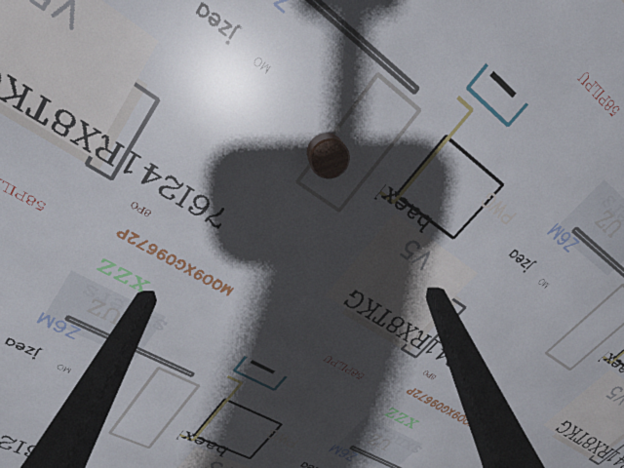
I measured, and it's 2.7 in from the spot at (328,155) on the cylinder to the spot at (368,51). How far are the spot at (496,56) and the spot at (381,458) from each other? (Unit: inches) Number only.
14.7
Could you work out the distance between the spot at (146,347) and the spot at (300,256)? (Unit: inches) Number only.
5.7
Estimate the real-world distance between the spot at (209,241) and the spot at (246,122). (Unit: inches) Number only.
3.5
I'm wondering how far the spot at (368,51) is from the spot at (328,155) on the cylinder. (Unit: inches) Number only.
2.7
